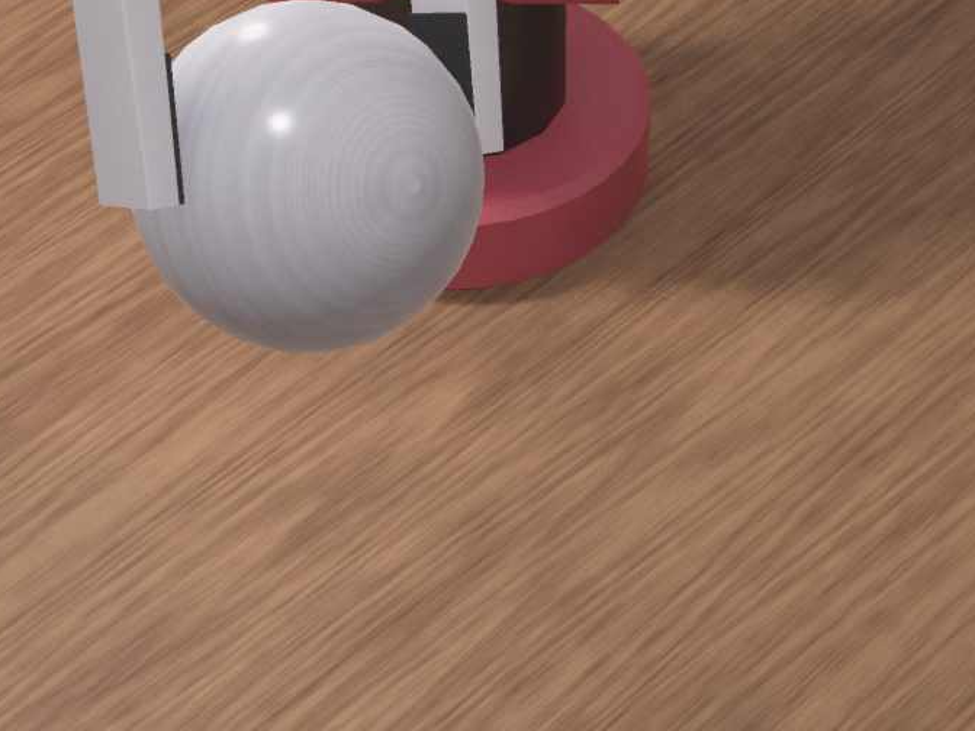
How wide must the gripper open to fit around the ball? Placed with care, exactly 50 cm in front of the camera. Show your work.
Distance ≈ 50.0 cm (given)
Edges: (179, 142), (476, 222)
Size in the image = √((476 − 179)² + (222 − 142)²) = 308 px
Focal length ≈ 3140 px
Actual size = distance × size in the image / focal length = 50.0 × 308 / 3140 = 4.9 cm
